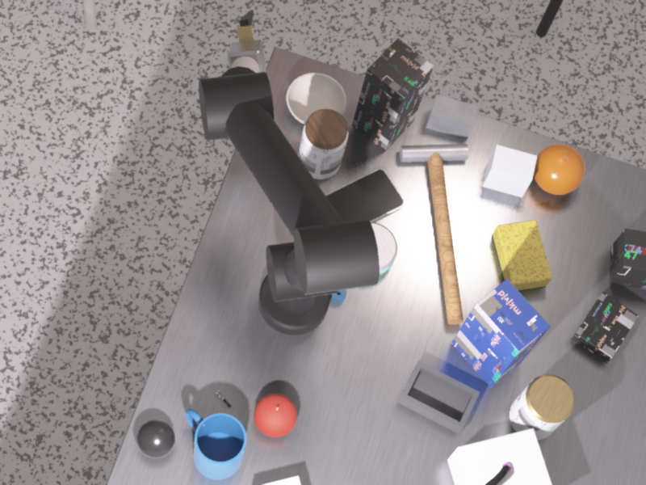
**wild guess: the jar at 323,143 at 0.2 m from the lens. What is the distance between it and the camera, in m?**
2.07

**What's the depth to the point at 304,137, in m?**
2.09

